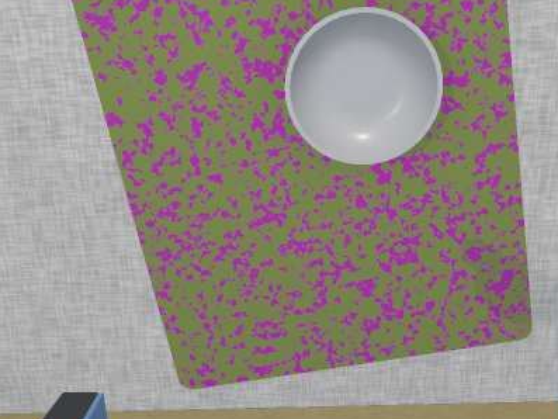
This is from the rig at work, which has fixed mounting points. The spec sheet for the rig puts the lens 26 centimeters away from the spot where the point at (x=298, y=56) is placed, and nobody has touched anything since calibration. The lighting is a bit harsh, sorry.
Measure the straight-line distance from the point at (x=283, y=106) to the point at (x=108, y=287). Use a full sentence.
Measured point to point, the point at (x=283, y=106) and the point at (x=108, y=287) are 13.2 centimeters apart.
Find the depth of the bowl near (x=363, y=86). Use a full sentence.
Along the camera's viewing axis, the bowl near (x=363, y=86) is 27.5 centimeters out.
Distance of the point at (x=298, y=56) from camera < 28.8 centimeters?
yes
